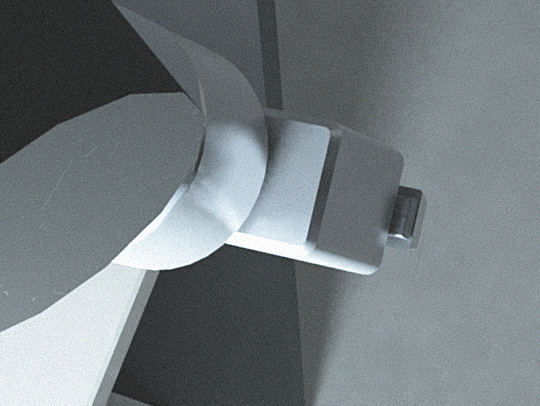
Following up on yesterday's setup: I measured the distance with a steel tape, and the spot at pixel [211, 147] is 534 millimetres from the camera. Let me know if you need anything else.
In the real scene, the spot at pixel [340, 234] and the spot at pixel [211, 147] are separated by 59 millimetres, point to point.
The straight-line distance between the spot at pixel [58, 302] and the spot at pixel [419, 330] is 827 millimetres.
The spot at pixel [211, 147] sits 534 millimetres from the camera.
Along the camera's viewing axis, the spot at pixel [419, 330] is 1743 millimetres out.
